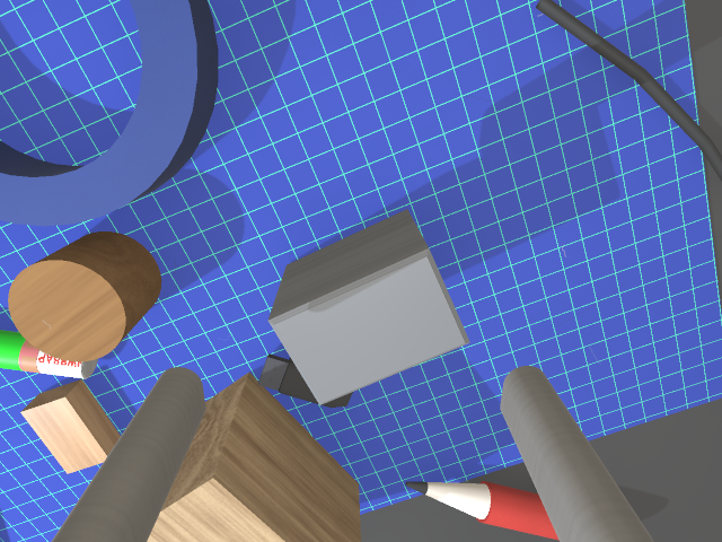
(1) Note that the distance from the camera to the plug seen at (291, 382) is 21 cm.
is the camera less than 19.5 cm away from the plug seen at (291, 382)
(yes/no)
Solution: no
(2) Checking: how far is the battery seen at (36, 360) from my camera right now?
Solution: 19.6 cm
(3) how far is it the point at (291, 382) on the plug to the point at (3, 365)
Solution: 12.1 cm
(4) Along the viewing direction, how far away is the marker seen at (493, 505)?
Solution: 23.1 cm
